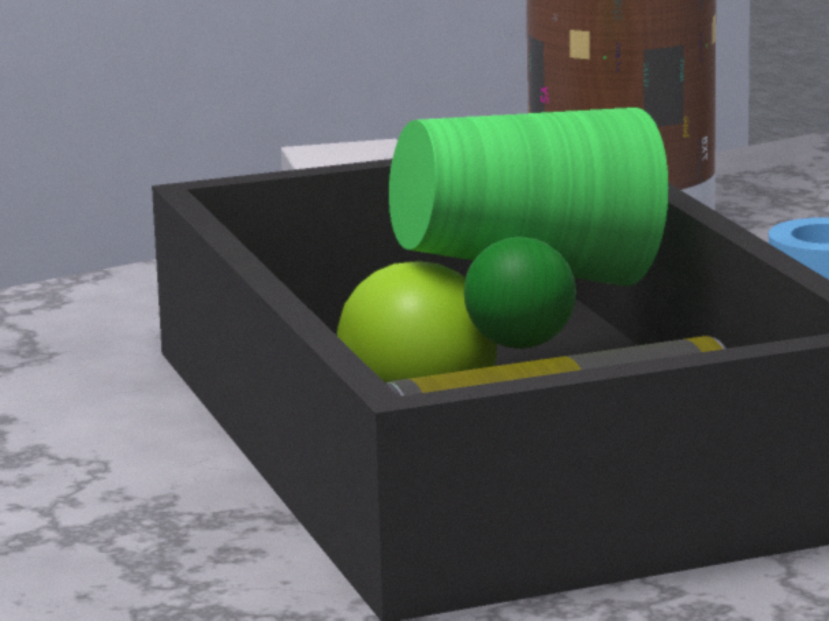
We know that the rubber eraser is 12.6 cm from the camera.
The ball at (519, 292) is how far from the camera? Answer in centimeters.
104.2 cm.
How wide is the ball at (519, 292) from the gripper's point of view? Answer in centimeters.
4.2 cm.
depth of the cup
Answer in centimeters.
106.6 cm.
